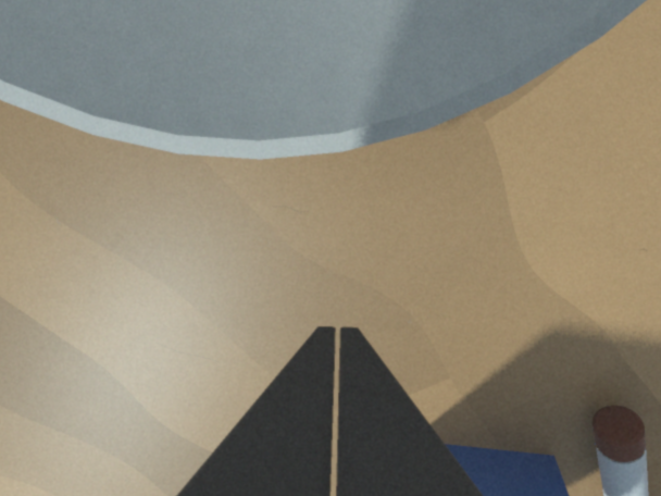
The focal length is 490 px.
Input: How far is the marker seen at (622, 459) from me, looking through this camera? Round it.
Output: About 0.14 metres.
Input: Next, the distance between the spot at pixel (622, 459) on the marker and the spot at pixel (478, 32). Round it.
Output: They're about 0.13 metres apart.
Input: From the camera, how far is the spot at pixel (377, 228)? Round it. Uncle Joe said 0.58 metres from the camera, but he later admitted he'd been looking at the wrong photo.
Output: Approximately 0.11 metres.
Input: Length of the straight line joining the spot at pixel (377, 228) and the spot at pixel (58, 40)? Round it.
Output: Close to 0.07 metres.
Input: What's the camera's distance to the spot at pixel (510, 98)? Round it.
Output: It's 0.09 metres away.
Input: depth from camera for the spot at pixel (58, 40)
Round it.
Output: Roughly 0.07 metres.
